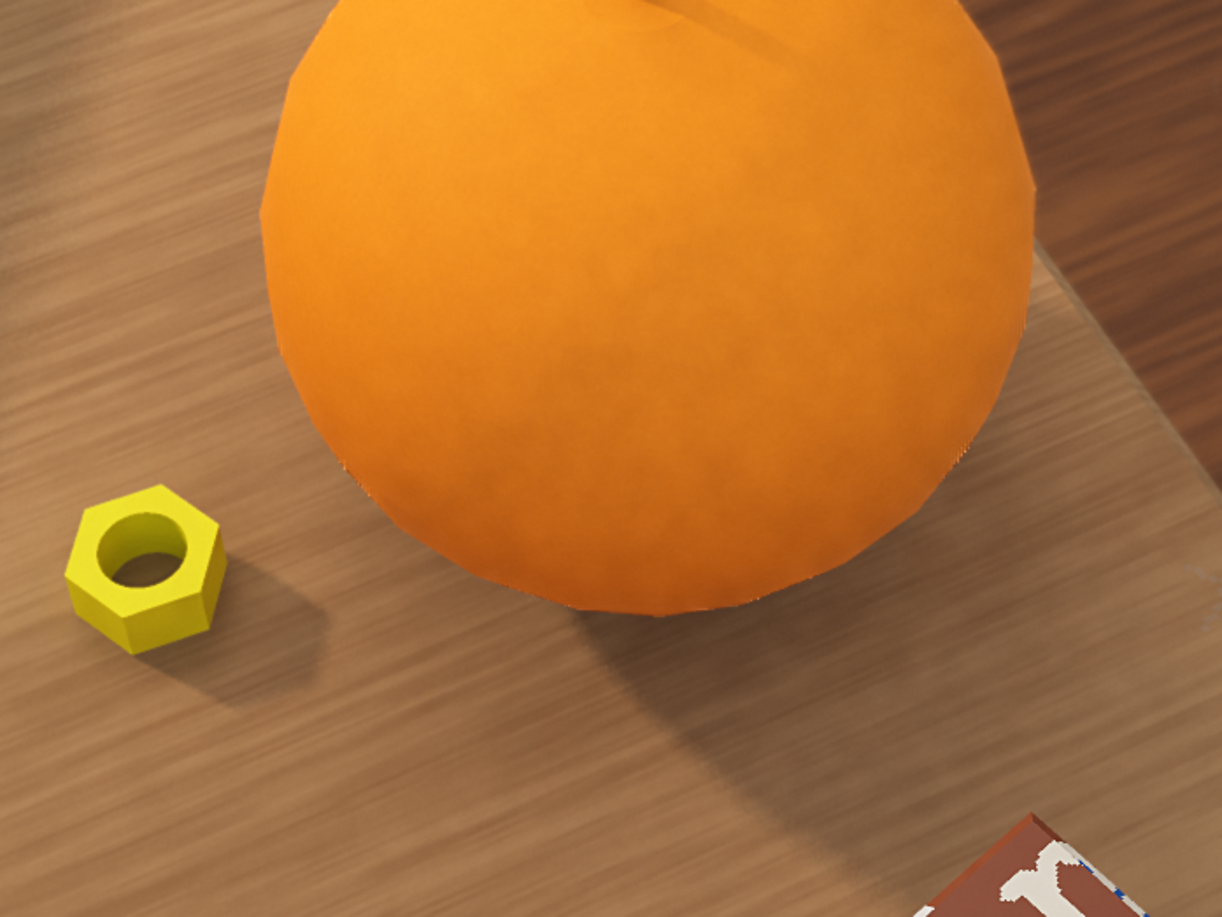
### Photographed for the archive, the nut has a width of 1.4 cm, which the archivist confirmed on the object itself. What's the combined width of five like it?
Going by the figure you gave, it's 7 cm.

